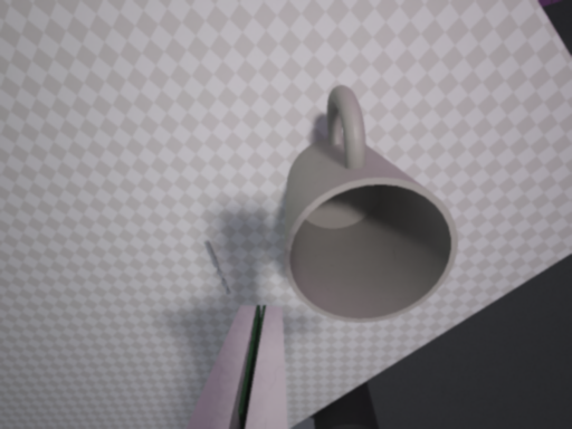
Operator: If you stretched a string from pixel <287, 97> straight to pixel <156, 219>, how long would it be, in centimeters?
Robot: Between pixel <287, 97> and pixel <156, 219>, the distance is 15.7 cm.
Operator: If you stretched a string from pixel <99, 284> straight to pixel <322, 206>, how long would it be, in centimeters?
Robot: A string stretched from pixel <99, 284> to pixel <322, 206> would measure 24.1 cm.
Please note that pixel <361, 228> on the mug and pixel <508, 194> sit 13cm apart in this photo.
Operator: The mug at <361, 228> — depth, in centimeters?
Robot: The camera is separated from the mug at <361, 228> by 22.7 cm.
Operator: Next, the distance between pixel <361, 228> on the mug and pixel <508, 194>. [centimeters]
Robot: The vector from pixel <361, 228> on the mug to pixel <508, 194> has a length of 13 cm.
